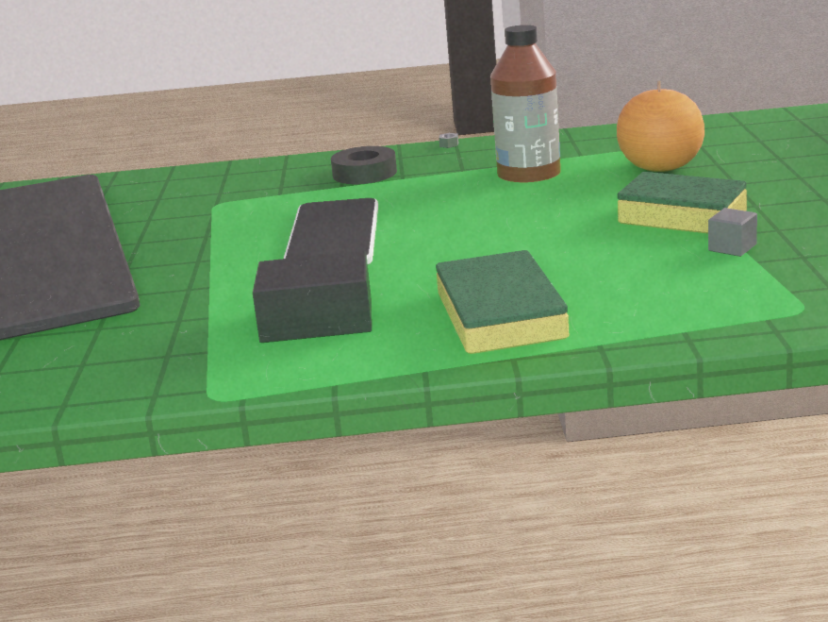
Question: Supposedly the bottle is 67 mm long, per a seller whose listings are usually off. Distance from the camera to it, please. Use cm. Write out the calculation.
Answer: Real size ≈ 14.5 cm
Endpoints: (520, 26), (529, 181)
Apparent size = √((529 − 520)² + (181 − 26)²) = 155 px
Focal length ≈ 1230 px
Distance = focal length × real size ÷ apparent size = 1230 × 14.5 ÷ 155 = 115.1 cm
